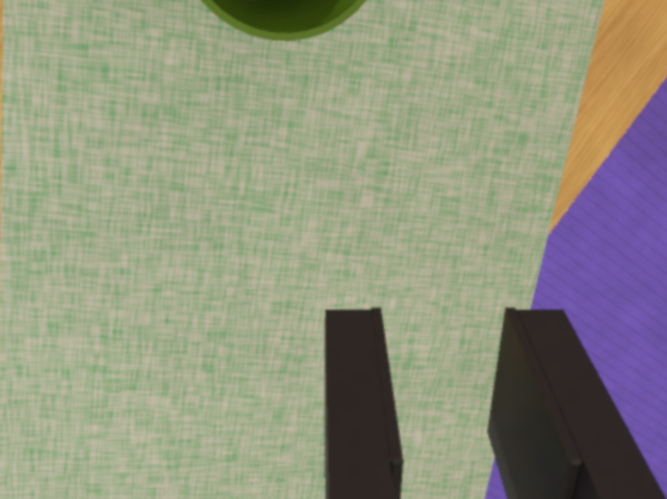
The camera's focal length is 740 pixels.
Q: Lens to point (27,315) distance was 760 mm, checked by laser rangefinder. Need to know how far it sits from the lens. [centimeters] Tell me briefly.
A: 76 cm, going by the figure you gave.
